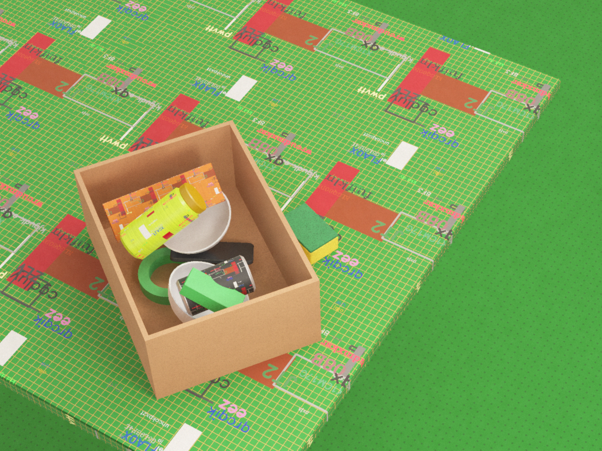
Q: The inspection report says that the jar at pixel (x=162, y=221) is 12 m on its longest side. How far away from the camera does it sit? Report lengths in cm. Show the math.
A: 12 m can't be right, so I'll go by the picture.
Actual span ≈ 15.5 cm
Endpoints: (126, 249), (199, 193)
Apparent span = sqrt((199 - 126)^2 + (249 - 193)^2) = 92 px
Focal length ≈ 1360 px
Distance = focal length * actual span / apparent span = 1360 * 15.5 / 92 = 229.1 cm
